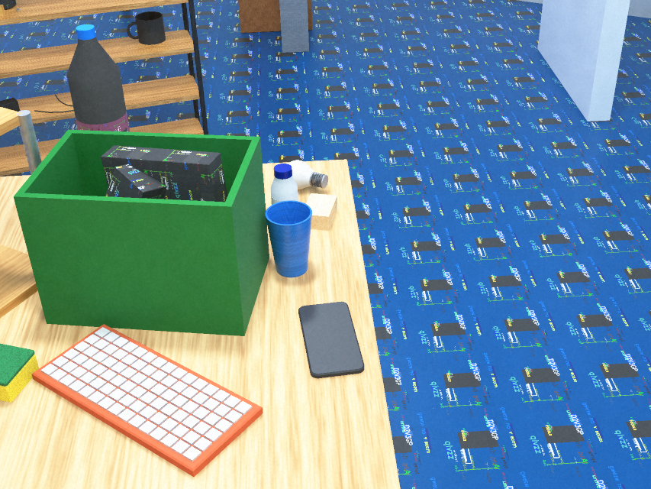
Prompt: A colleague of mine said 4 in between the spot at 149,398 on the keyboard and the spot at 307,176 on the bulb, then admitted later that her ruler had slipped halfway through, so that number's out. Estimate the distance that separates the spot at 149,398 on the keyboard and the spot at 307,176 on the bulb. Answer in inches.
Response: 23

